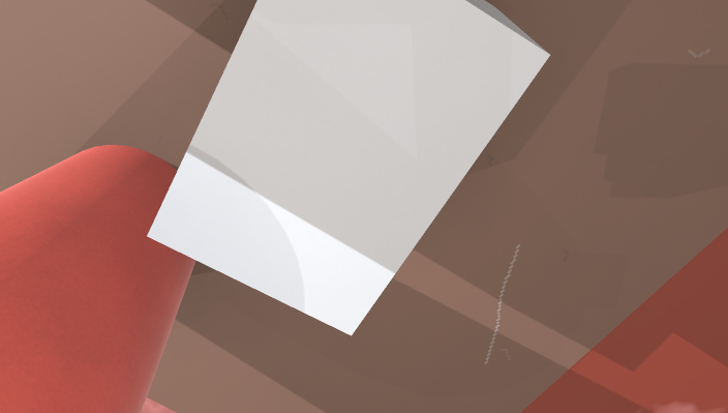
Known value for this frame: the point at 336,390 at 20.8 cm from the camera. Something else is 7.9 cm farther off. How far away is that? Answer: Going by the figure you gave, it's 28.7 cm.
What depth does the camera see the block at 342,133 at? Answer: That's 10.6 cm.
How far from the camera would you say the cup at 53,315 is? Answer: That's 10.1 cm.
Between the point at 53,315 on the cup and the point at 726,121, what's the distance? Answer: It comes to 16.7 cm.
